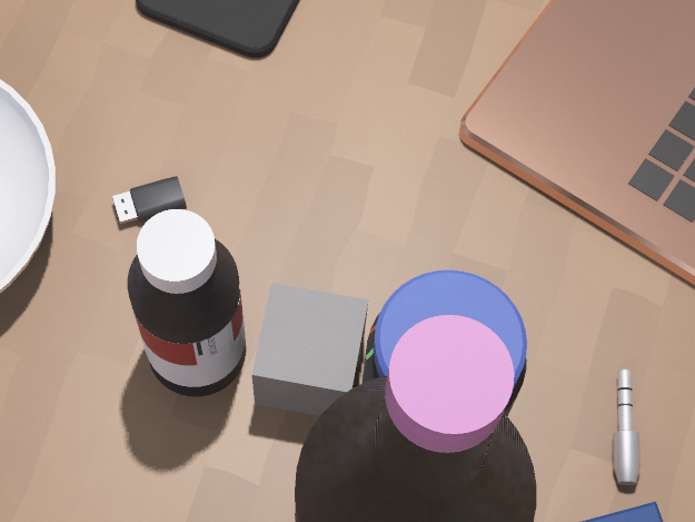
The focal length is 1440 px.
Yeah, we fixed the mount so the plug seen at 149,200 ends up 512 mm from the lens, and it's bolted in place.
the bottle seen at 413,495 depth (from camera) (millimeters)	299
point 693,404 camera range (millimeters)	497
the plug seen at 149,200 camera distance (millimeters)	512
